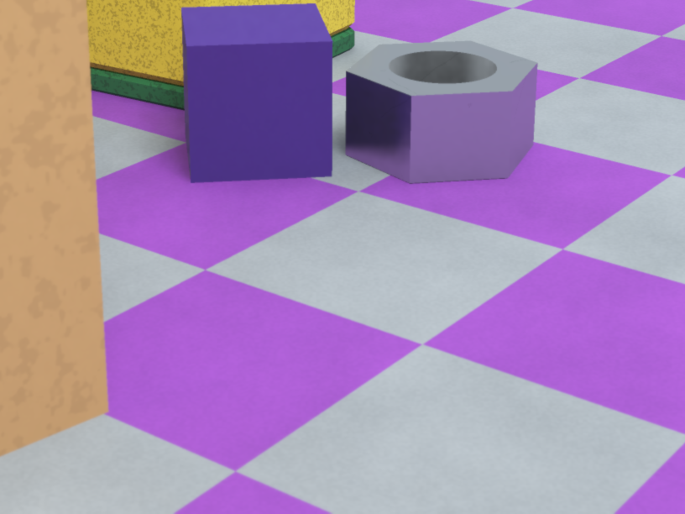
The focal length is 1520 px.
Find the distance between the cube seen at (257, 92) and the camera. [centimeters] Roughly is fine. 33 cm
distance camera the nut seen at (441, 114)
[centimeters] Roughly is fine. 33 cm
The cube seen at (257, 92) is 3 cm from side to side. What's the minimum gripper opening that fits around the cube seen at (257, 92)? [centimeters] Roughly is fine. 3 cm
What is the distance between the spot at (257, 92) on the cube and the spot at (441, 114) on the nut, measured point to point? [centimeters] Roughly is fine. 4 cm
